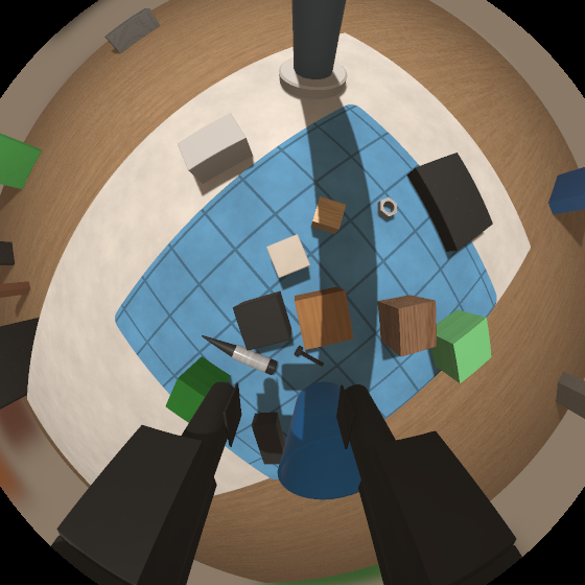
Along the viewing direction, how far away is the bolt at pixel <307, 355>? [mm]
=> It's 220 millimetres away.
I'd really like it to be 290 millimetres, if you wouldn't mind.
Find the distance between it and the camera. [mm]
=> That's 220 millimetres.
